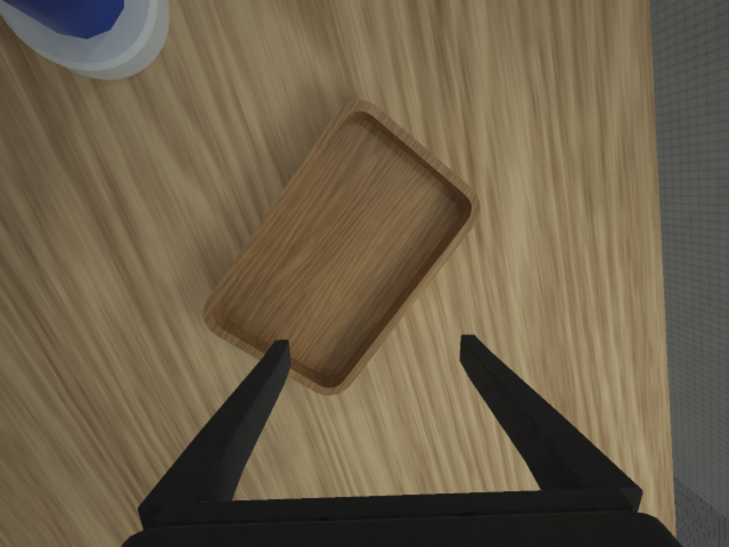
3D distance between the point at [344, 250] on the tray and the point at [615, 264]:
246 millimeters.
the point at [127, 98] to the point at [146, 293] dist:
136 millimeters.
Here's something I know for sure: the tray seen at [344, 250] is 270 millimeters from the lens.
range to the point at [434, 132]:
261 millimeters.
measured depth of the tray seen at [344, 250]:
270 millimeters.
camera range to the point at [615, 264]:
309 millimeters.
